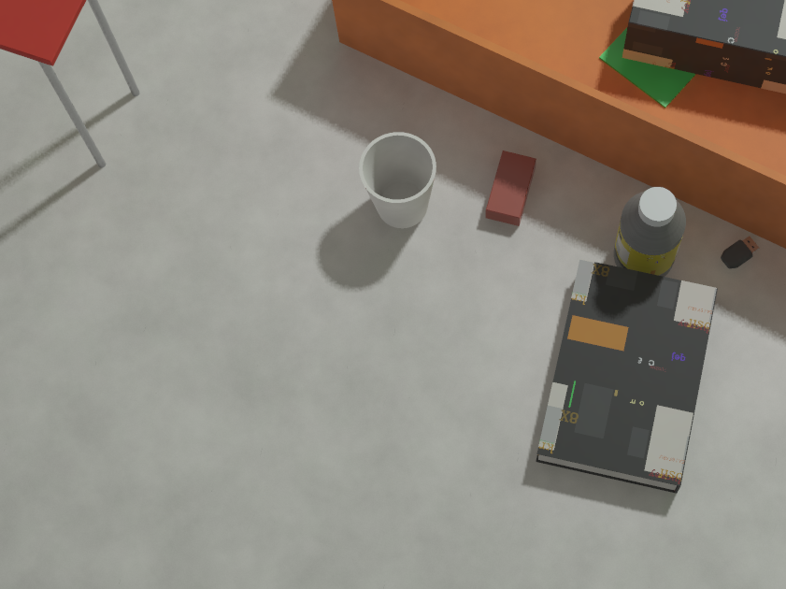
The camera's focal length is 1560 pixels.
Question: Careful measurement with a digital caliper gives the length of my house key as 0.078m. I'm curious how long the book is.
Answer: 0.18m

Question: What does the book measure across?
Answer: 0.12m

